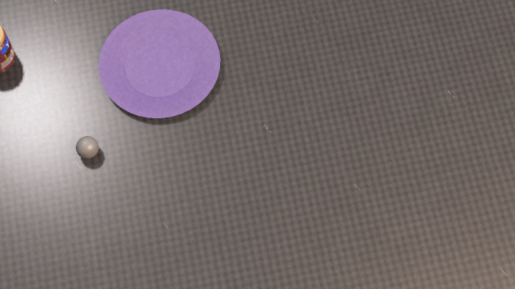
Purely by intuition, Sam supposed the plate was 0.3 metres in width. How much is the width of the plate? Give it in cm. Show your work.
Distance from the camera ≈ 216.8 cm
Opposite edges: (99, 63), (219, 63)
Size in pixels = 219 - 99 = 120 px
Focal length ≈ 1110 px
Real size = distance from the camera × size in pixels / focal length = 216.8 × 120 / 1110 = 23.4 cm
